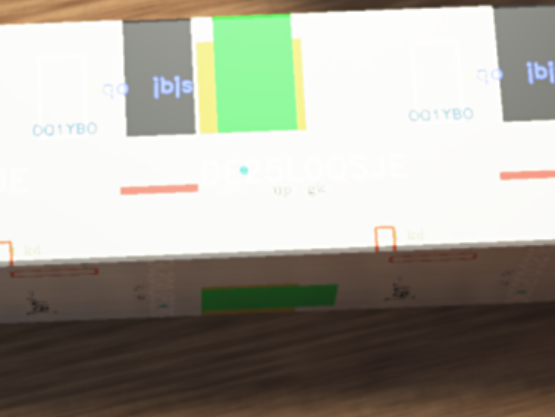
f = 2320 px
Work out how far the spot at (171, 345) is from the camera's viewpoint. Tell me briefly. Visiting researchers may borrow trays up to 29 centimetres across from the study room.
The range from the camera to the spot at (171, 345) is 45.4 centimetres.

